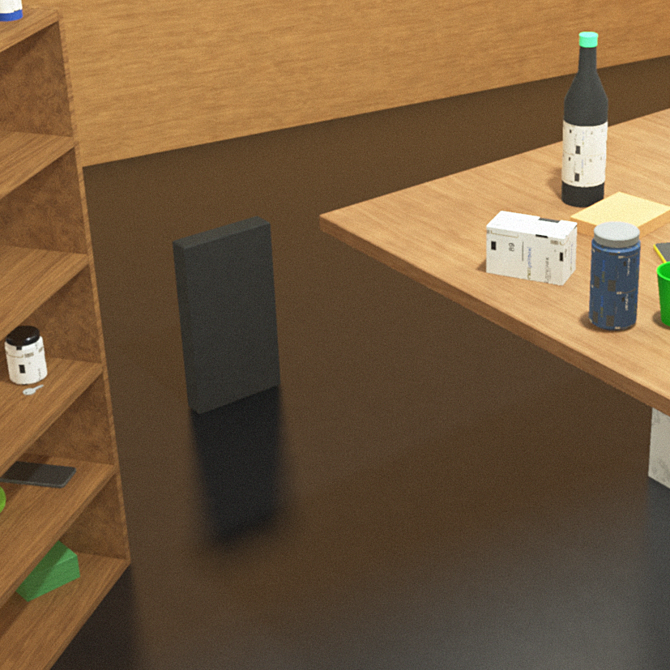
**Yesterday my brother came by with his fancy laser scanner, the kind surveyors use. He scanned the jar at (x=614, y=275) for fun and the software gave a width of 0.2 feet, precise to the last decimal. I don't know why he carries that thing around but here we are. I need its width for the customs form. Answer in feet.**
0.2 feet

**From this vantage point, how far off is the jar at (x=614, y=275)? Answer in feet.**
6.2 feet

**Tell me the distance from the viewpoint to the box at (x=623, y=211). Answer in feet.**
7.3 feet

